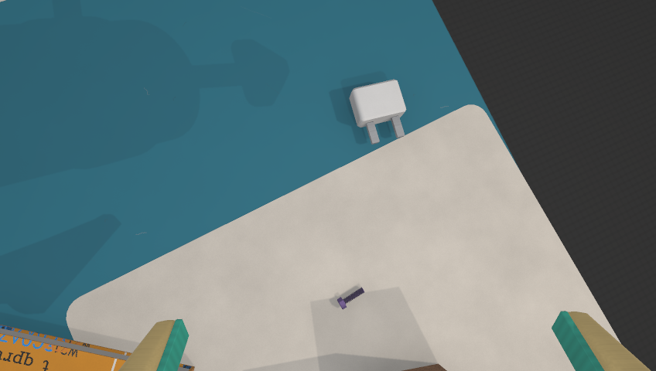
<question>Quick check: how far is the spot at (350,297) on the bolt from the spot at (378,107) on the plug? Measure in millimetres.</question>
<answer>153</answer>
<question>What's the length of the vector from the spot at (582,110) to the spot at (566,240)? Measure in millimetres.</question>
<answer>453</answer>
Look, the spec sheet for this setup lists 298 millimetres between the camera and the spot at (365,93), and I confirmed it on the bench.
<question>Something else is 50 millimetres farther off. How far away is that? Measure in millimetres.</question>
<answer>348</answer>
